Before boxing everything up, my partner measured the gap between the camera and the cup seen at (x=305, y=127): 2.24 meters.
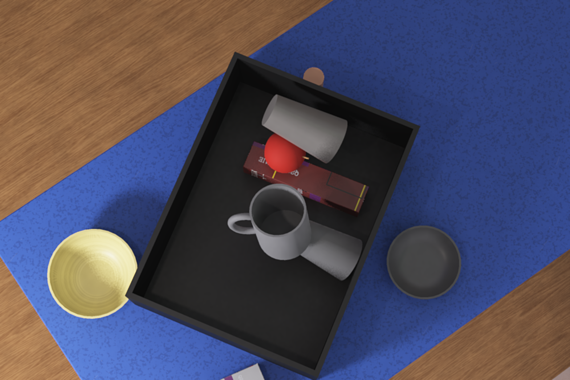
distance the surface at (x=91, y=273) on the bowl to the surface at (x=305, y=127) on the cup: 0.57 meters
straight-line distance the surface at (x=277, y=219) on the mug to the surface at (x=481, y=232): 0.46 meters
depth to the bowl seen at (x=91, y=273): 2.38 meters
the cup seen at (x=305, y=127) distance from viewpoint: 2.24 meters
